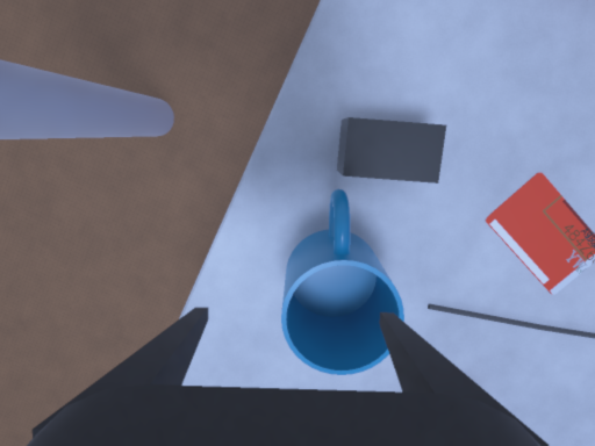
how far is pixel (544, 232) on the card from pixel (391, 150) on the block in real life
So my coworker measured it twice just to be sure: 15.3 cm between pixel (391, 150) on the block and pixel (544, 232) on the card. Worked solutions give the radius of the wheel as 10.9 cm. 15.3 cm
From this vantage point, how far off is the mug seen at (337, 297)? 34.1 cm
